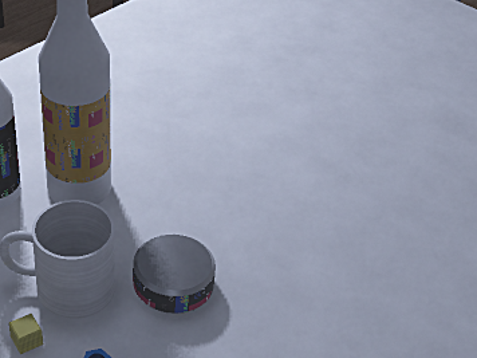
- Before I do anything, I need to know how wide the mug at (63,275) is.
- 9.5cm
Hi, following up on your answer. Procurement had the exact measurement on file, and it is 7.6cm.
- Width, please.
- 7.6cm
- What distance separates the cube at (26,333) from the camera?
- 68.3cm
